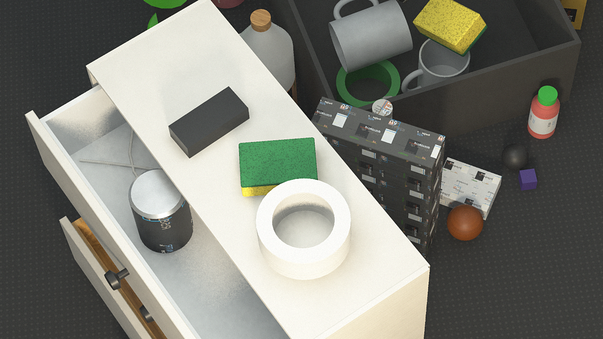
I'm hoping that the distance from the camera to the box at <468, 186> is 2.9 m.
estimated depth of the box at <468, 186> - 2.33 m
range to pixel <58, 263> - 2.33 m
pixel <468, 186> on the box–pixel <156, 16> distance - 0.61 m
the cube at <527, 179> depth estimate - 2.34 m
